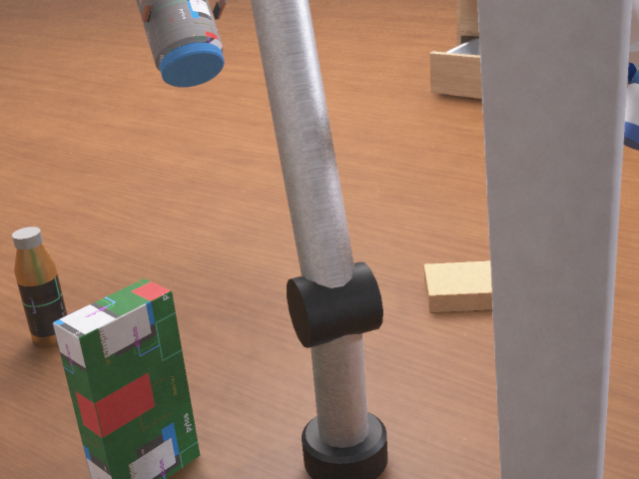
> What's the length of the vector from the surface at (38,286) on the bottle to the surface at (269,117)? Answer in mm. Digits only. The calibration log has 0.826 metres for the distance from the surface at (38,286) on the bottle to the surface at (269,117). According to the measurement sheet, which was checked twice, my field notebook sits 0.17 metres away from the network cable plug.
826
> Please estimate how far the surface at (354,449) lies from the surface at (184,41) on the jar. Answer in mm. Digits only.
519
